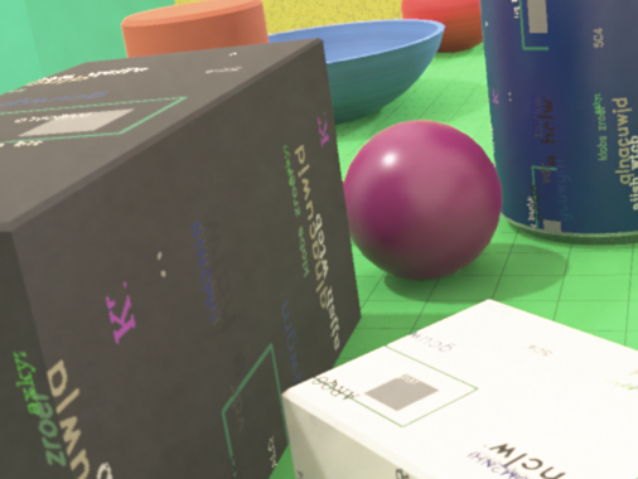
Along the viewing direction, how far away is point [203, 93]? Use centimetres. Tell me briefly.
17.4cm, roughly.
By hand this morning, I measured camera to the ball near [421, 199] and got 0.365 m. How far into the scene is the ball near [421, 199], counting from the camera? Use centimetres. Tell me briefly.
The camera is 36.5cm from the ball near [421, 199].
